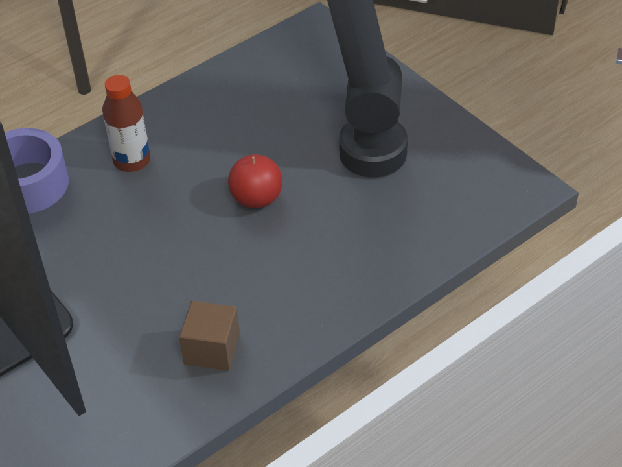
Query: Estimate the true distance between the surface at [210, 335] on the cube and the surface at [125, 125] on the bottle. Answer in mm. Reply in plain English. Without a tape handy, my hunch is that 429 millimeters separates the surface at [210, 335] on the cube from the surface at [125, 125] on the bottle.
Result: The 3D distance between the surface at [210, 335] on the cube and the surface at [125, 125] on the bottle comes to 322 millimeters.
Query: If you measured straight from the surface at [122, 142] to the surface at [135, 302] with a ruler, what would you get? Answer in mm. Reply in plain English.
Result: The vector from the surface at [122, 142] to the surface at [135, 302] has a length of 219 millimeters.
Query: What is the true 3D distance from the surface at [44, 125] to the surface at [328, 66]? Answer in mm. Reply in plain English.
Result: The 3D distance between the surface at [44, 125] and the surface at [328, 66] comes to 1013 millimeters.
